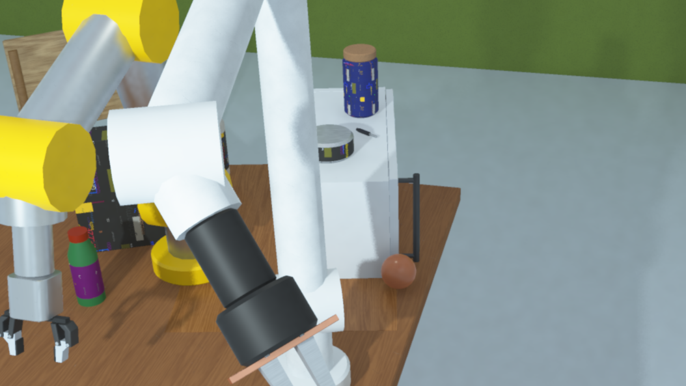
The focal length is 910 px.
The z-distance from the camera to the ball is 144 centimetres.
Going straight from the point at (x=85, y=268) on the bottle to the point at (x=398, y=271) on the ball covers 49 centimetres.
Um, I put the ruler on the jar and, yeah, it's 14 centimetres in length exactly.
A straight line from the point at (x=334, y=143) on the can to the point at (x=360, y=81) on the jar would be 20 centimetres long.
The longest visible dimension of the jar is 14 centimetres.
